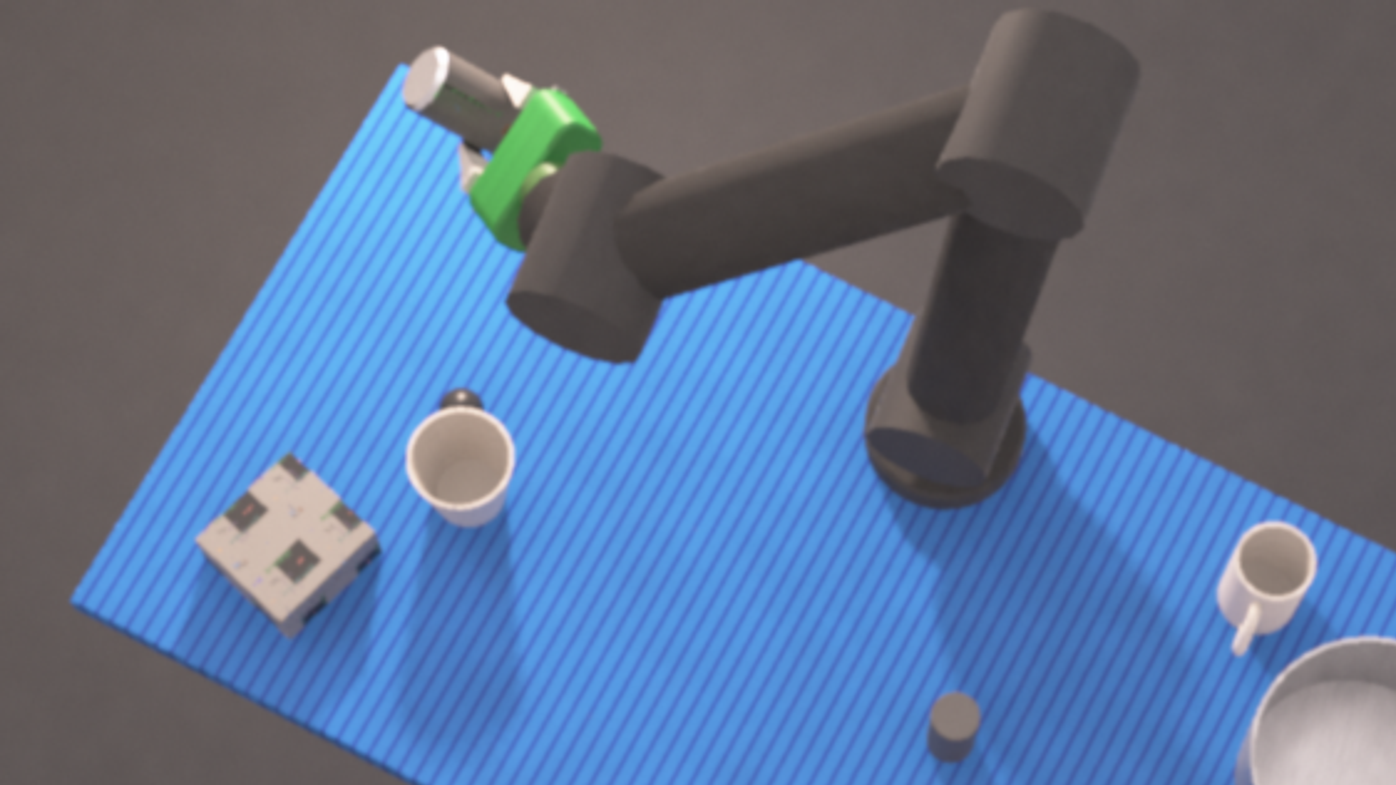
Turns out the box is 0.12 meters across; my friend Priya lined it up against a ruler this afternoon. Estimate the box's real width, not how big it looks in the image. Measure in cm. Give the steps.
Physical span = 12.0 cm (from the question)
So the width is 12.0 cm.
